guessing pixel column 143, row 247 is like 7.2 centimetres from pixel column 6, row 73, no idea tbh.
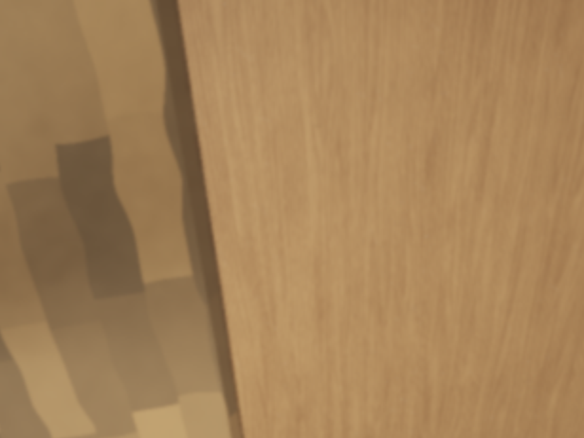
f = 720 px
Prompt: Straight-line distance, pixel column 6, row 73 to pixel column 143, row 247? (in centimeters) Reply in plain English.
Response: Taking depth into account, pixel column 6, row 73 and pixel column 143, row 247 are 3.4 centimetres apart.

